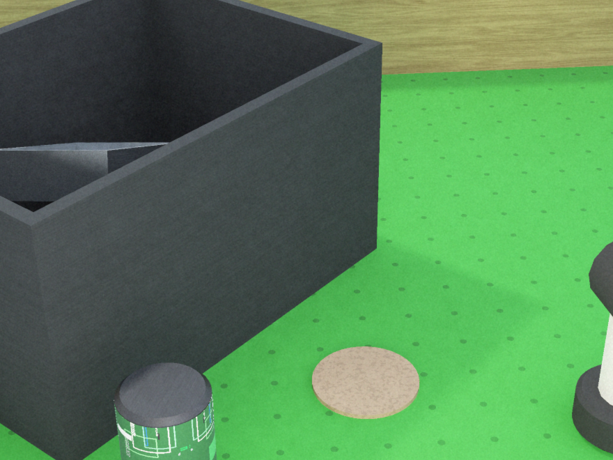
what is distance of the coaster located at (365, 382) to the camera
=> ~96 centimeters.
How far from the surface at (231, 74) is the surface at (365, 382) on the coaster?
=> ~36.7 centimeters.
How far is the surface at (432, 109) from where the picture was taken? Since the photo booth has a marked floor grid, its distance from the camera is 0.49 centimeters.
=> I think there's been a mix-up: it looks like 141.1 centimeters, not 0.49 centimeters.
